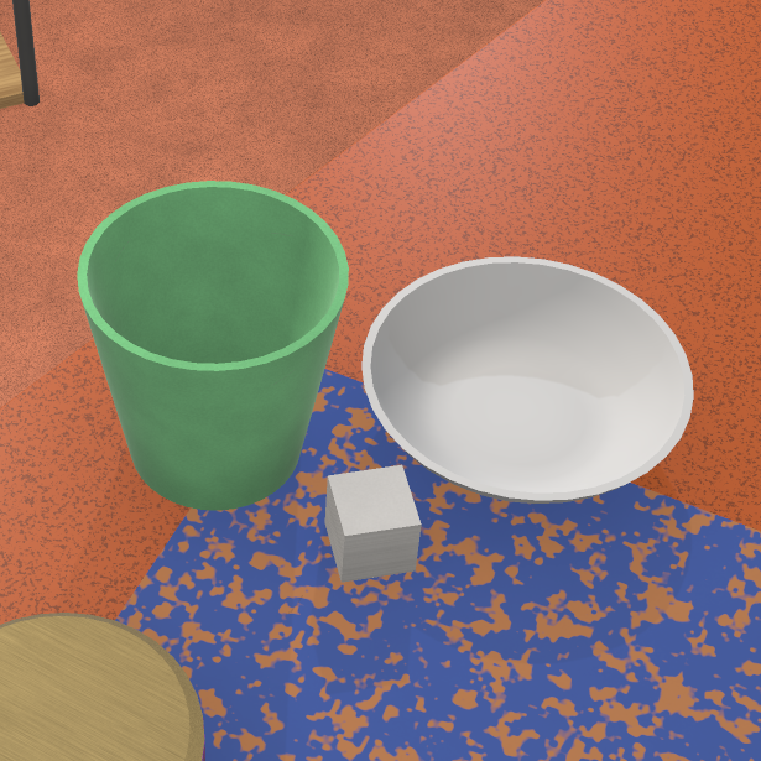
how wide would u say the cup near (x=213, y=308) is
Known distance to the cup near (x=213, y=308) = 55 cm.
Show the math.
Depth = 55.0 cm (from the question)
Edge pixels: (107, 377), (343, 303)
Size in the image = √((343 − 107)² + (377 − 303)²) = 247 px
Focal length ≈ 1780 px
True size = depth × size in the image / focal length = 55.0 × 247 / 1780 = 7.6 cm
